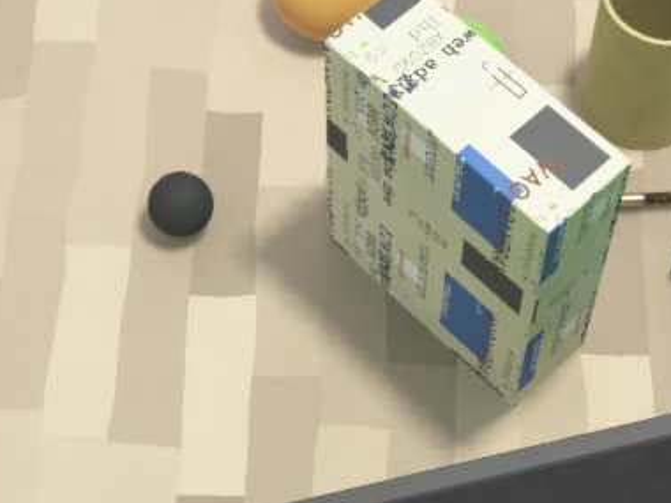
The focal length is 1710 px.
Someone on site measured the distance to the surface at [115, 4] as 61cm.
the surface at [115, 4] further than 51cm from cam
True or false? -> True
